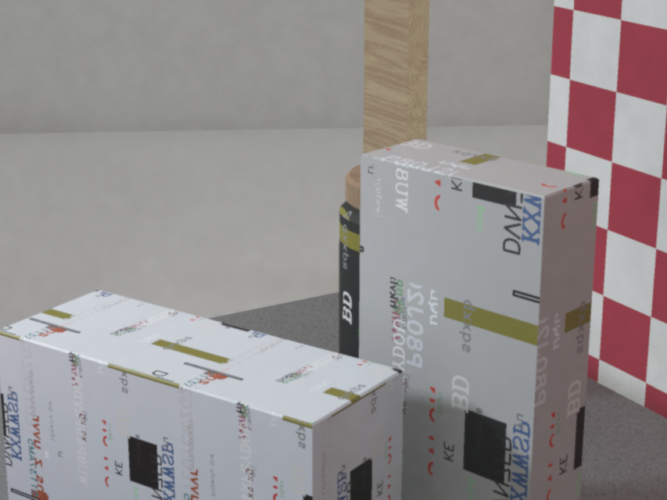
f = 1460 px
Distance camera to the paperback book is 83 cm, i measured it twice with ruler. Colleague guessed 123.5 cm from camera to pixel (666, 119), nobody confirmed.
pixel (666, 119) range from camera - 91 cm
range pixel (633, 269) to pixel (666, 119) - 10.7 cm
